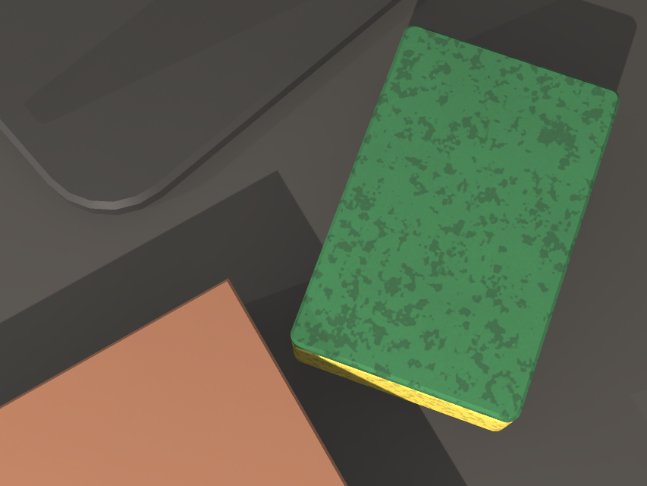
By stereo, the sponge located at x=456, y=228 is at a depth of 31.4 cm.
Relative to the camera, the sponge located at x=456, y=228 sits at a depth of 31.4 cm.
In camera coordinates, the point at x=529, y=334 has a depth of 30.6 cm.
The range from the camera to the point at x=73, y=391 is 29.7 cm.
